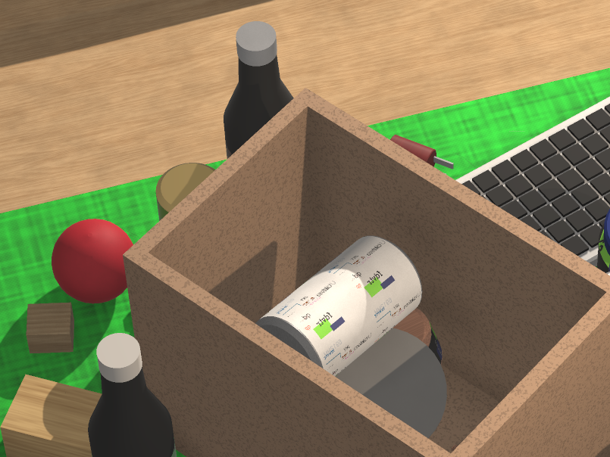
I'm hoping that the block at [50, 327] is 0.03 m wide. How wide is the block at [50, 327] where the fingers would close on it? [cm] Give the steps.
Distance: about 232.6 cm
Edge pixels: (26, 327), (73, 327)
Size in pixels = 73 - 26 = 47 px
Focal length: about 3000 px
Actual size = distance * size in pixels / focal length = 232.6 * 47 / 3000 = 3.6 cm
